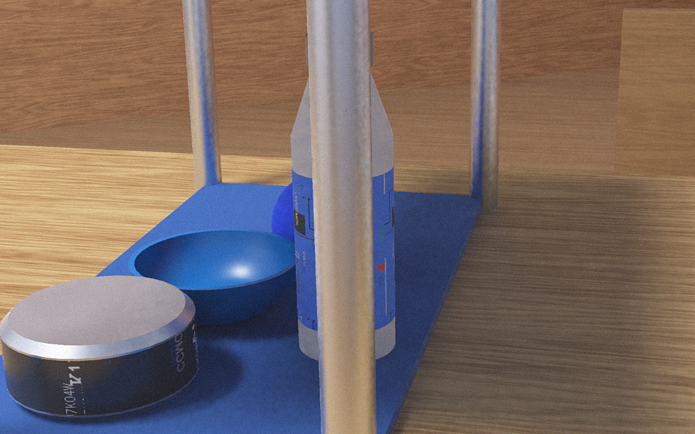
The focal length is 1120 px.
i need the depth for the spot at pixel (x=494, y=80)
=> Close to 28.2 inches.
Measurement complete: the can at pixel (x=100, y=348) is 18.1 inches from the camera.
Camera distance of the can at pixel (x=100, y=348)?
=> According to the information above, 18.1 inches.
